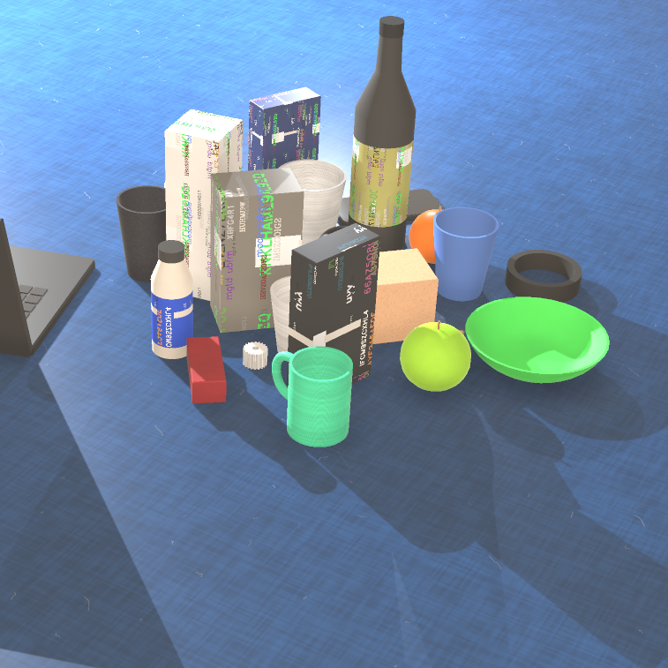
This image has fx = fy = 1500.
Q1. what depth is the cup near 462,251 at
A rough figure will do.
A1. Around 6 ft

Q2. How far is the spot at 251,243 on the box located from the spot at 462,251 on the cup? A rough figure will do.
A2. Around 1 ft

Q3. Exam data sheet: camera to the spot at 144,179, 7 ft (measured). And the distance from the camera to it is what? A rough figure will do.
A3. 7 ft

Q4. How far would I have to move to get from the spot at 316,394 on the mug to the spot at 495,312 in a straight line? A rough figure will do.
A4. Around 1 ft

